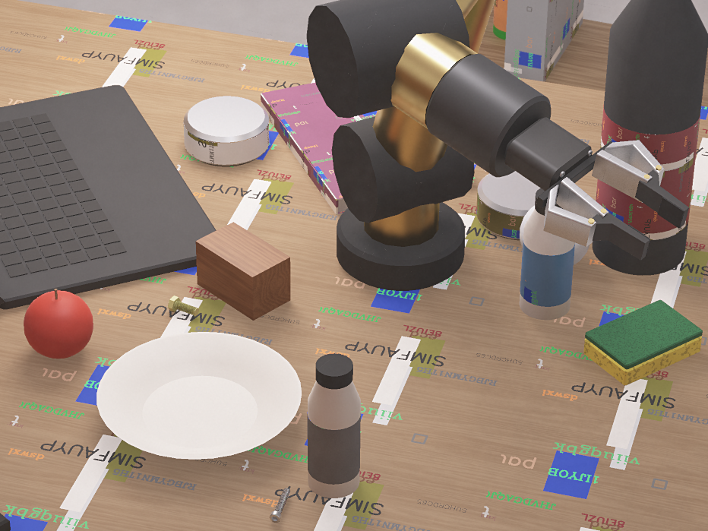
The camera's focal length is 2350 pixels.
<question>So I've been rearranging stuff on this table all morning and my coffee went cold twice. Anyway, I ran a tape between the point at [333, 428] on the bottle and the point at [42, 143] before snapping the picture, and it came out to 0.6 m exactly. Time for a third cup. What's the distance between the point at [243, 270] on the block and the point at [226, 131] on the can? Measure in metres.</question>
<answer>0.26 m</answer>
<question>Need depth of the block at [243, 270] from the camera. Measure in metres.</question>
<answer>2.11 m</answer>
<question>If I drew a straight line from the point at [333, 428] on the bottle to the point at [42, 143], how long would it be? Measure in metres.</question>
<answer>0.6 m</answer>
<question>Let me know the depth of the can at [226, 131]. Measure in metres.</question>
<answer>2.33 m</answer>
